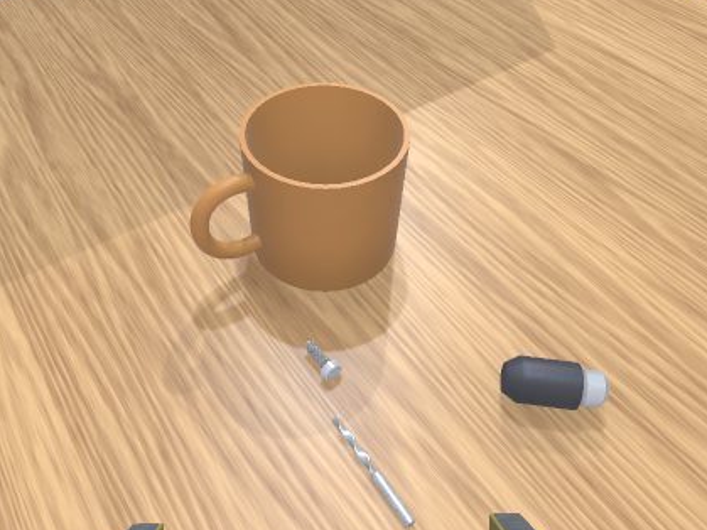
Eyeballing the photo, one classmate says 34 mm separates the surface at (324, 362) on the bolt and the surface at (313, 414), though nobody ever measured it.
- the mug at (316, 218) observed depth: 305 mm
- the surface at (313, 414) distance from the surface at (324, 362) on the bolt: 27 mm
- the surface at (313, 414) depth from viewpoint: 299 mm
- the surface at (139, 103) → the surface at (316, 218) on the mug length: 238 mm
